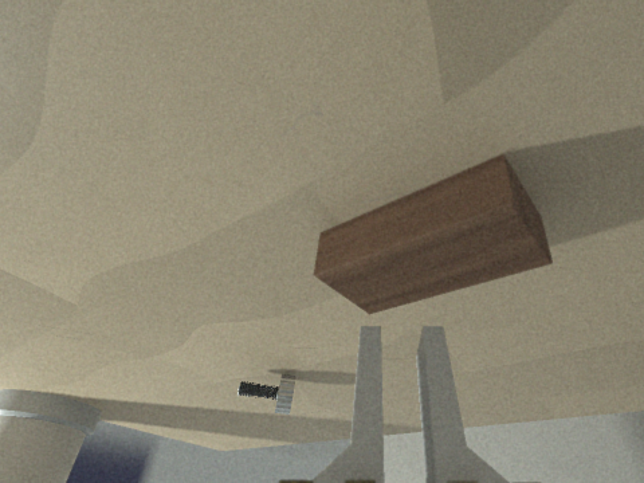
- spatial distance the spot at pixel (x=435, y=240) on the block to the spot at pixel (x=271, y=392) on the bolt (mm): 196
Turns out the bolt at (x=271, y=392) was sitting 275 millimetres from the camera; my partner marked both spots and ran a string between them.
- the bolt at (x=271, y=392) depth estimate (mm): 275
